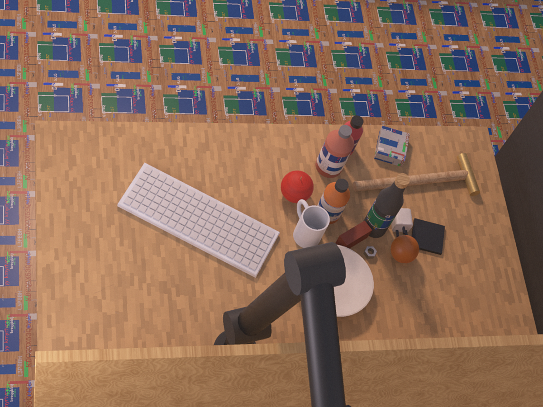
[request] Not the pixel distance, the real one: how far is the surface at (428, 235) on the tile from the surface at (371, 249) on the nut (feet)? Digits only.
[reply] 0.5
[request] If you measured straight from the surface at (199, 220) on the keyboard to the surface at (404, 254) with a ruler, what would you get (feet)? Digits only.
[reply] 1.6
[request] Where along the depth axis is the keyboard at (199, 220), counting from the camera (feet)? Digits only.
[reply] 8.2
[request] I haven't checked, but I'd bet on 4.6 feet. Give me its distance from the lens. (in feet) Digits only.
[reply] 8.2
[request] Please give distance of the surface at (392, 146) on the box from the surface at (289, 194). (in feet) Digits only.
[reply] 1.1
